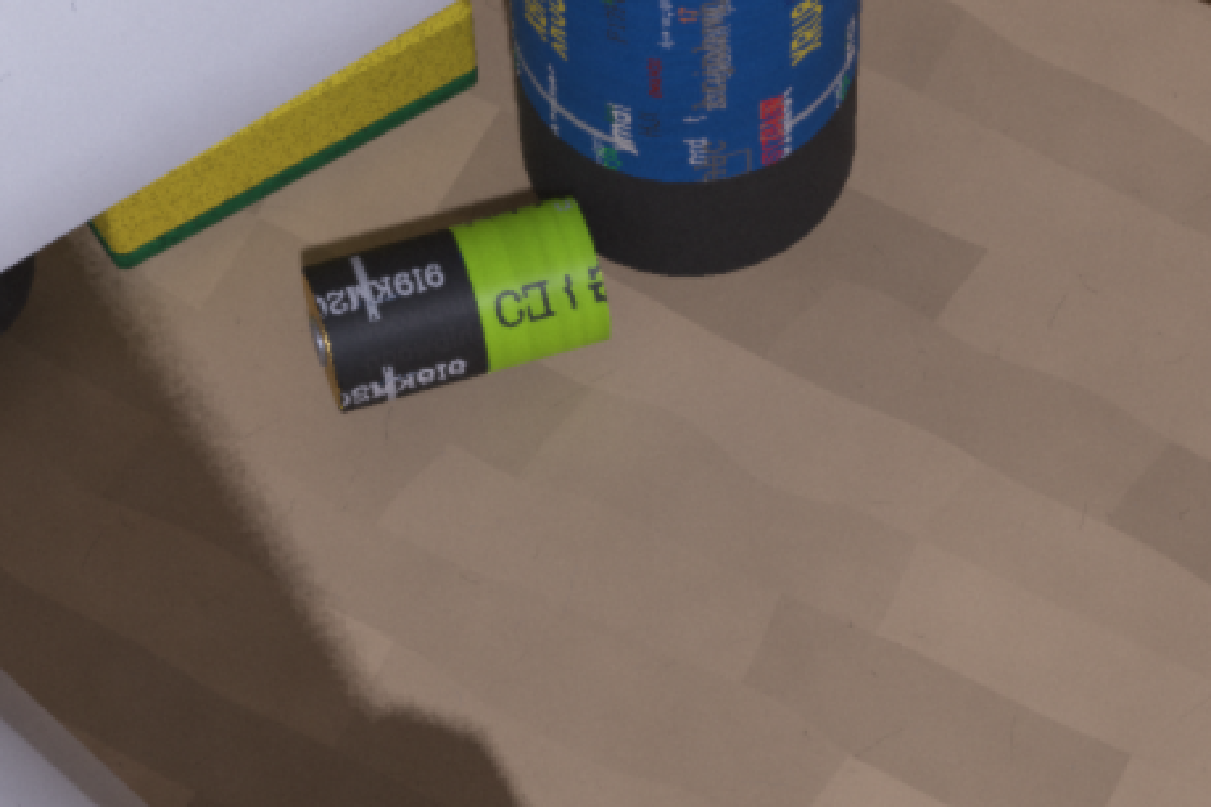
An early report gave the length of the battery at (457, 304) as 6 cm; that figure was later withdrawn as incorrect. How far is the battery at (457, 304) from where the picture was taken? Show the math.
Real span ≈ 6.3 cm
Edges: (316, 342), (598, 265)
Span in the image = √((598 − 316)² + (342 − 265)²) = 292 px
Focal length ≈ 5050 px
Depth = focal length × real span ÷ span in the image = 5050 × 6.3 ÷ 292 = 109.0 cm
